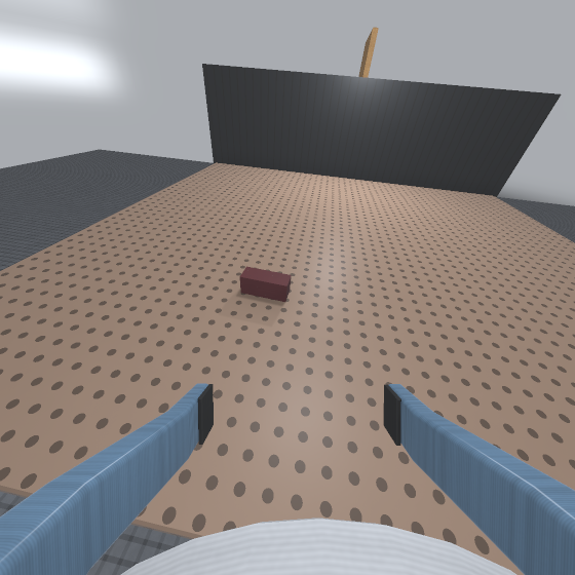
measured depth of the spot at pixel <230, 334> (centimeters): 27.7
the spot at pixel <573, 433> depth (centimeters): 21.6
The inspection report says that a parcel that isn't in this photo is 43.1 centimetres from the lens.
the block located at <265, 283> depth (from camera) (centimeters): 31.5
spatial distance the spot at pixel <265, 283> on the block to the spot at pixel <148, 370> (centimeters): 16.3
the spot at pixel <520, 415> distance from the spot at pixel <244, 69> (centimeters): 104.7
